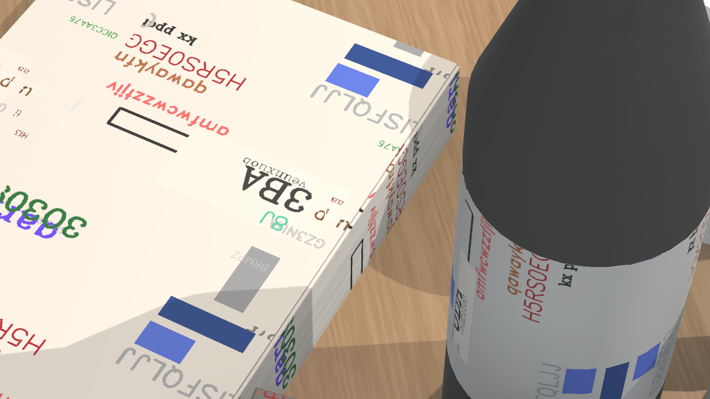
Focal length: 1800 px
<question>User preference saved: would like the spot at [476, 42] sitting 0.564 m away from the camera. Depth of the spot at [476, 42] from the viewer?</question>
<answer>It's about 0.611 m away.</answer>
